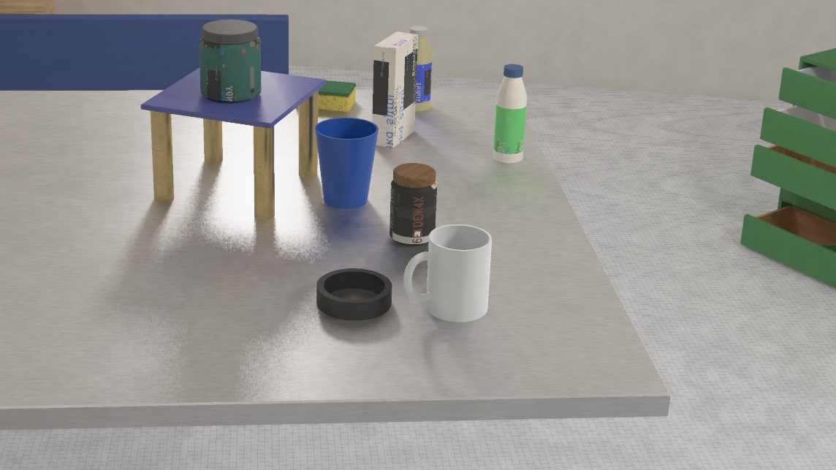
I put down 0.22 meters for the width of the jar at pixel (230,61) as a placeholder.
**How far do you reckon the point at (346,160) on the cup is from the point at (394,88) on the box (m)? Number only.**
0.26

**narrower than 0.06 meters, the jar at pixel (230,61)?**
no

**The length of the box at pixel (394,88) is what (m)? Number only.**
0.19

